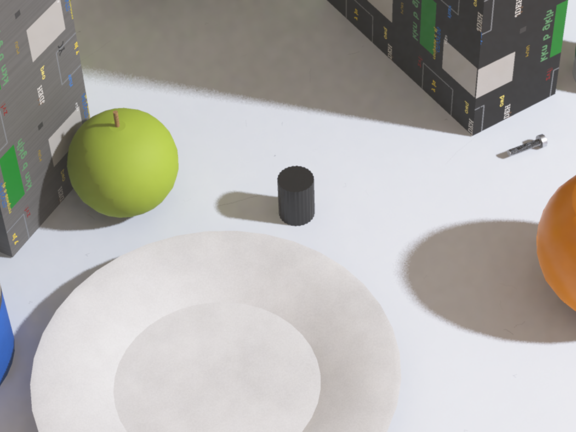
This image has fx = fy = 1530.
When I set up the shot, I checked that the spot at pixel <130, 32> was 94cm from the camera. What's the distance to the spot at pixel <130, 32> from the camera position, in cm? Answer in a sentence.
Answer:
No need to estimate: it's 94cm.
